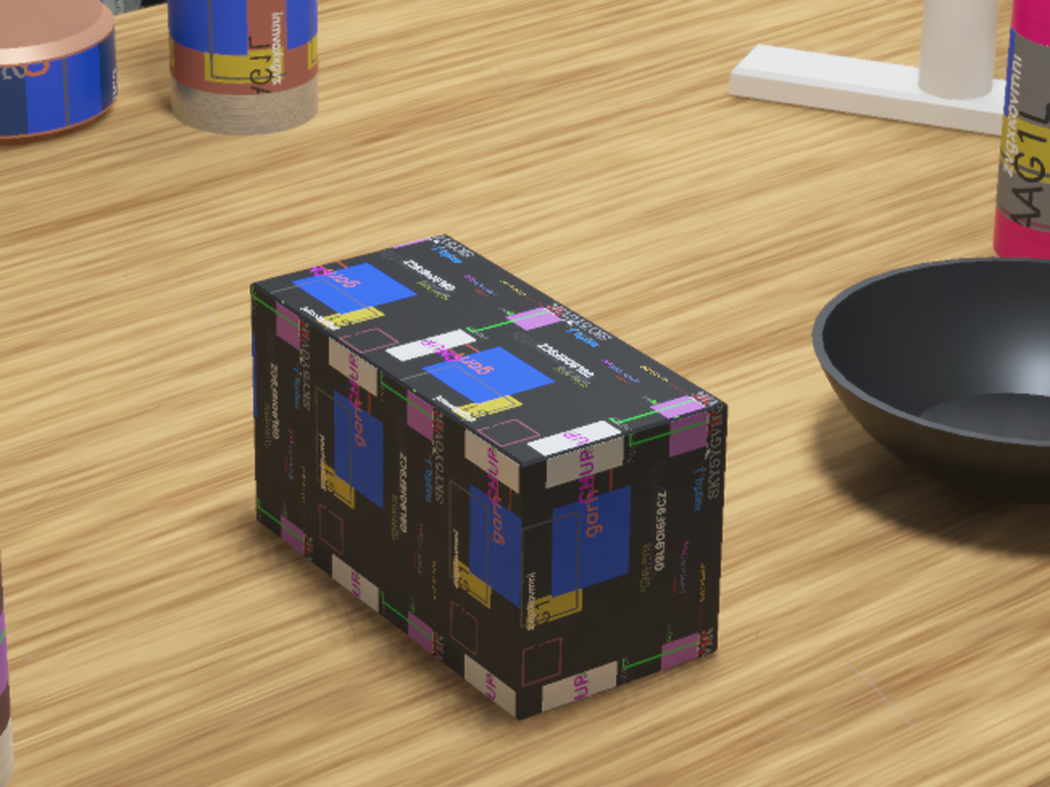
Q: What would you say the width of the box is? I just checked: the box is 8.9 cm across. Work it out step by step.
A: True size = 8.9 cm (given)
Answer: 8.9 cm
